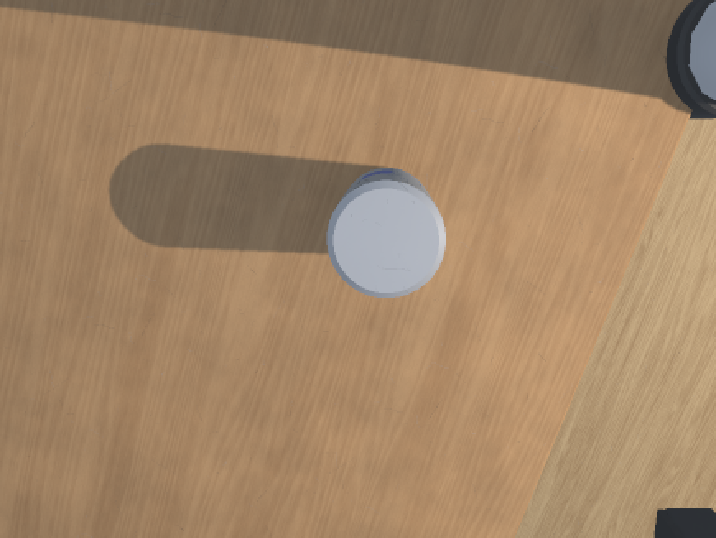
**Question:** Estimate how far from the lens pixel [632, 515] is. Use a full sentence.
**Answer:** Measured from the camera, pixel [632, 515] is 139.4 cm away.

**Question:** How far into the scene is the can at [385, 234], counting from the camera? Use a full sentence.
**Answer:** The camera is separated from the can at [385, 234] by 34 cm.

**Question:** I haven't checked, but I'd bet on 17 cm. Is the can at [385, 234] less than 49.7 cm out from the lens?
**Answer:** yes

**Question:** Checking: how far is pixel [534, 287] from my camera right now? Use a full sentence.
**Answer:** Pixel [534, 287] is at a depth of 46.6 cm.

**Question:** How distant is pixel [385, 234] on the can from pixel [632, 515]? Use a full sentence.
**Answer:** Between pixel [385, 234] on the can and pixel [632, 515], the distance is 135.5 cm.

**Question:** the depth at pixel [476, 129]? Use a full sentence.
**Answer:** Pixel [476, 129] sits 44.3 cm from the camera.

